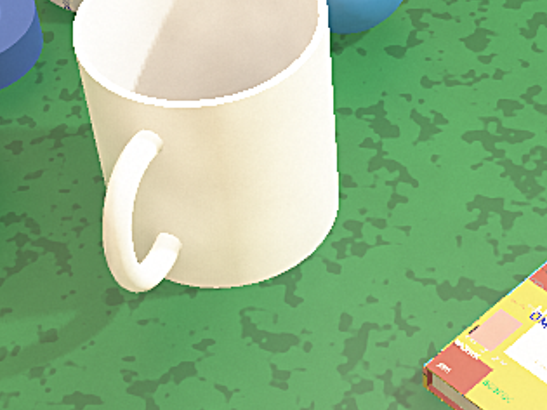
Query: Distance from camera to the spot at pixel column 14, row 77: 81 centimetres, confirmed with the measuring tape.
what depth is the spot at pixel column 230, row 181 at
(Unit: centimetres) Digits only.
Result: 65
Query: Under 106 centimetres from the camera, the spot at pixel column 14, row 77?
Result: yes
